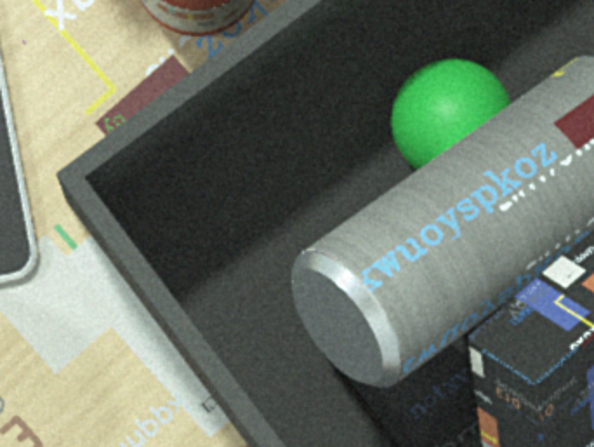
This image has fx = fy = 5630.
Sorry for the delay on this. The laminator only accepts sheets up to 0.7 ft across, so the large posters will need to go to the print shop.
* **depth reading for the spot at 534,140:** 6.2 ft
